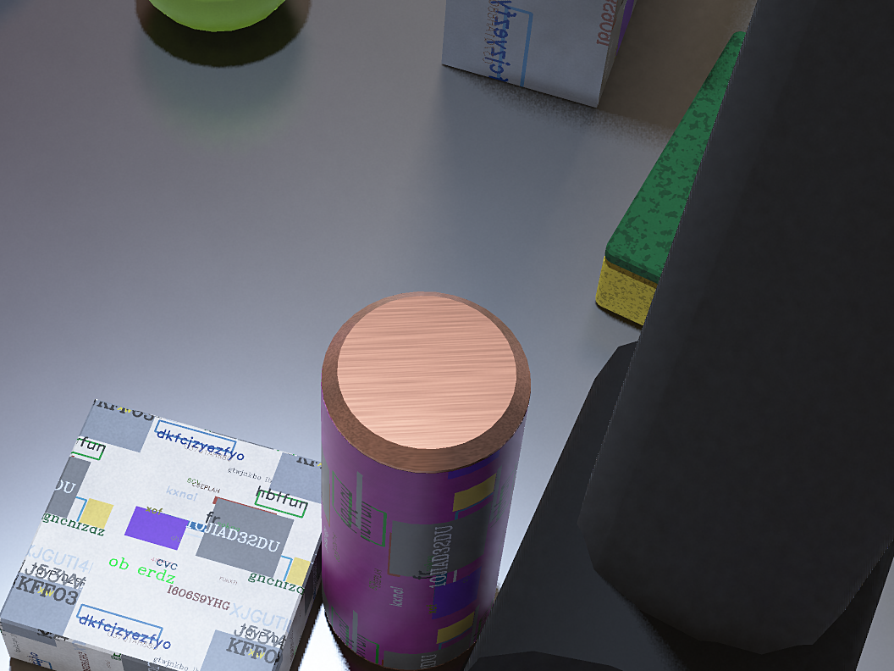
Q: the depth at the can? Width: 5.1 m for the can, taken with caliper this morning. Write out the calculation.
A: 5.1 m can't be right, so I'll go by the picture.
True size ≈ 5.1 cm
Opposite edges: (322, 481), (515, 481)
Apparent size = 515 - 322 = 193 px
Focal length ≈ 1940 px
Depth = focal length · true size / apparent size = 1940 · 5.1 / 193 = 51.3 cm
